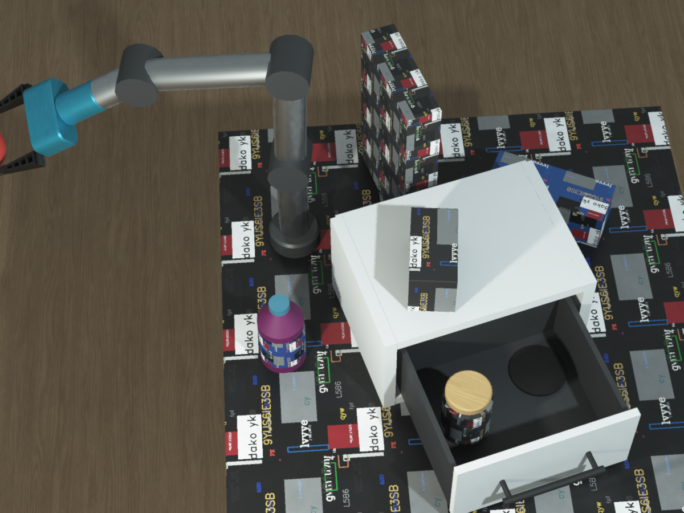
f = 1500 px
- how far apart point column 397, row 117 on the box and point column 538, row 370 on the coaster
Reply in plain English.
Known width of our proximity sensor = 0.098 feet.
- Somewhere around 1.4 feet.
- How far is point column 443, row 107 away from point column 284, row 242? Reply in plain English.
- About 4.5 feet.
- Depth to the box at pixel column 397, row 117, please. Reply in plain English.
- Depth: 7.2 feet.
